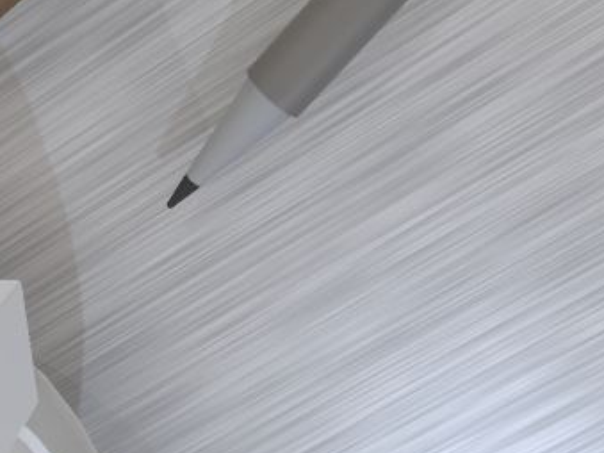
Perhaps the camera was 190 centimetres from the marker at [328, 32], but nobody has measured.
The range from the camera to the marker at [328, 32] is 19.7 centimetres.
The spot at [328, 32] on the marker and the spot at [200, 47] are 3.7 centimetres apart.
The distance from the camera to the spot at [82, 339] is 24.9 centimetres.
